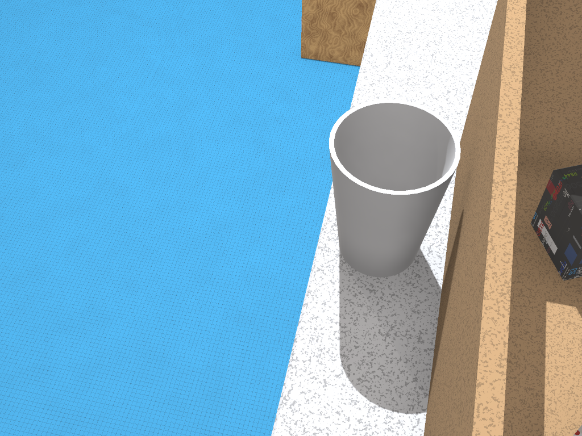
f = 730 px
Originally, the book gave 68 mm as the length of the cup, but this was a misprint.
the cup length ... 115 mm.
